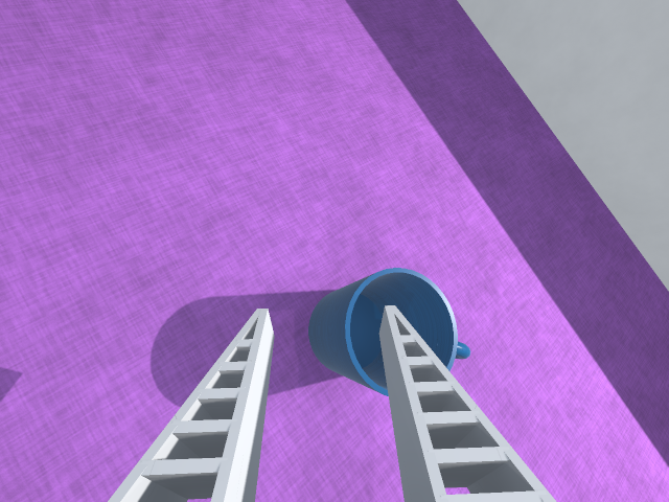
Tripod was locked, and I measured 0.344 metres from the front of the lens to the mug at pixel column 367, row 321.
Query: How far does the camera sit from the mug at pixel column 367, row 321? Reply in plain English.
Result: The answer is 0.344 metres.
